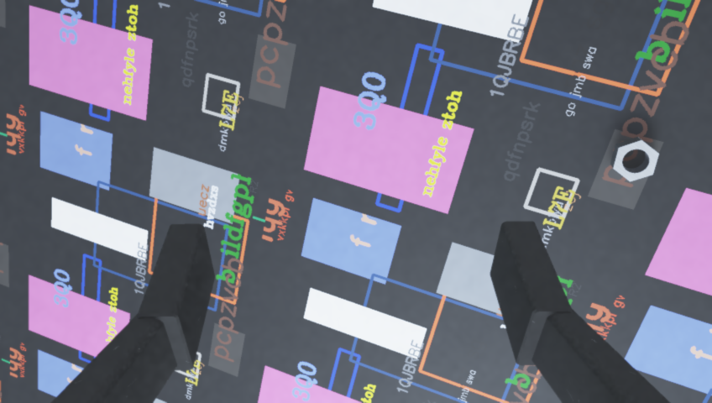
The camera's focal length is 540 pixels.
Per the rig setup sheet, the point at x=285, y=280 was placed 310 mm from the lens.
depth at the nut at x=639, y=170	237 mm
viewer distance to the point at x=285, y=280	310 mm
